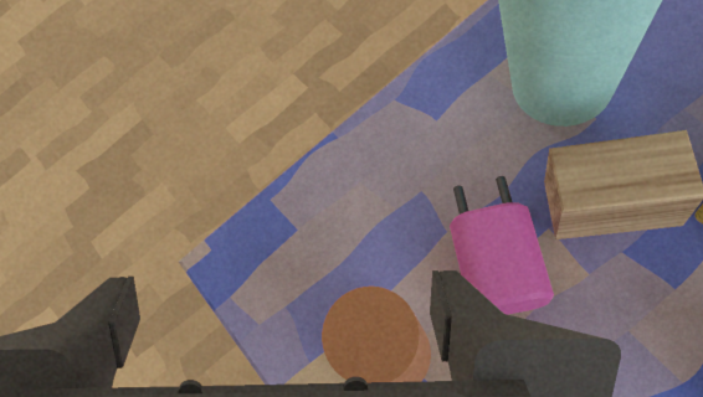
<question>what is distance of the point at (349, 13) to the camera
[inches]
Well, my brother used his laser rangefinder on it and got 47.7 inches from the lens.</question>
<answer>Based on your figure, 47.7 inches.</answer>
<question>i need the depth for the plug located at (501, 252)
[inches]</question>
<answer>10.9 inches from the camera.</answer>
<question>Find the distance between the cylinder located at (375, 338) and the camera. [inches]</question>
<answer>The camera is 10 inches from the cylinder located at (375, 338).</answer>
